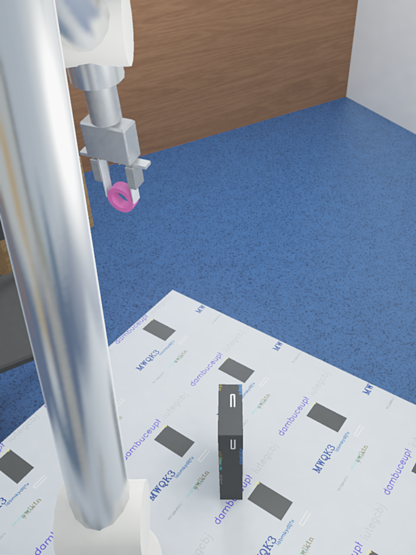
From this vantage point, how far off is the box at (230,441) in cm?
84.6 centimeters
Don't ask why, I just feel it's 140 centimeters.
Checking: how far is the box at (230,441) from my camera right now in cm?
84.6 centimeters
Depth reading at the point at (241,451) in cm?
86.1 centimeters
